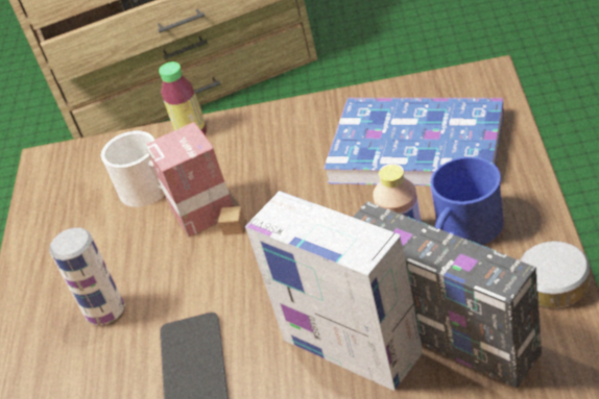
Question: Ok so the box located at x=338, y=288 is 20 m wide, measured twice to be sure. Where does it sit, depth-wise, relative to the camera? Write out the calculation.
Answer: 20 m can't be right, so I'll go by the picture.
Actual size: about 20.3 cm
Endpoints: (253, 247), (416, 321)
Apparent size = sqrt((416 - 253)^2 + (321 - 247)^2) = 179 px
Focal length: about 1010 px
Distance from the camera = focal length * actual size / apparent size = 1010 * 20.3 / 179 = 114.5 cm
